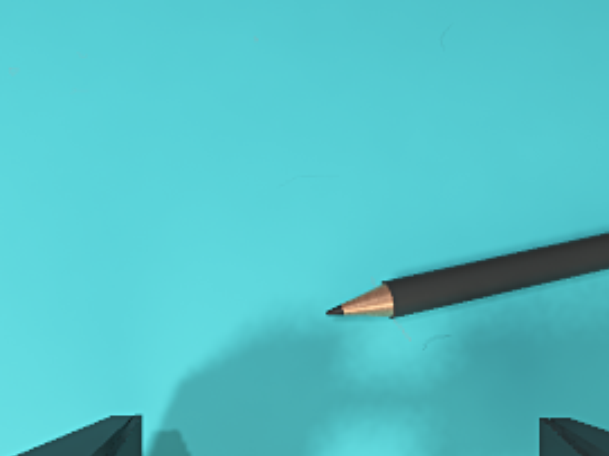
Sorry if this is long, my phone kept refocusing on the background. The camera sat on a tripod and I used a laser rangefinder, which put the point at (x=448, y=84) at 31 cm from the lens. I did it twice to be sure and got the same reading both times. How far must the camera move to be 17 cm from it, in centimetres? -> 14 cm
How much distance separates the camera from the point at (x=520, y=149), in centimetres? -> about 29 cm
